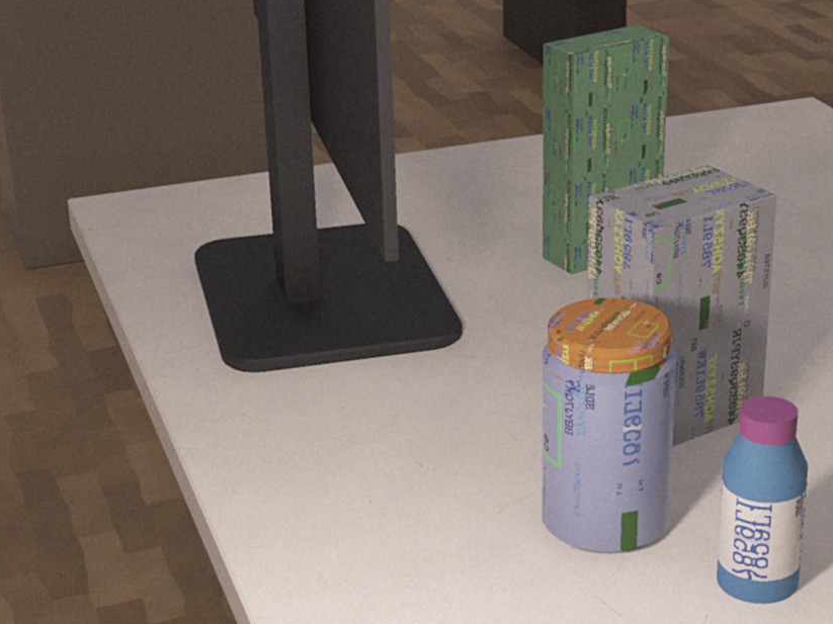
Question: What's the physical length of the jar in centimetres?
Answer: approximately 14.3 cm

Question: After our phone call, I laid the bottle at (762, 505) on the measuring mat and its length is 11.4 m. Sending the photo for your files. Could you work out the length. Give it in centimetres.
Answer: Roughly 11.4 cm. The 11.4 m figure must have the wrong number or unit.

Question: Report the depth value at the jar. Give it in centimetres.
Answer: approximately 91.3 cm

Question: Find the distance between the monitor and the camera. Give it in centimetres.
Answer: approximately 101.4 cm

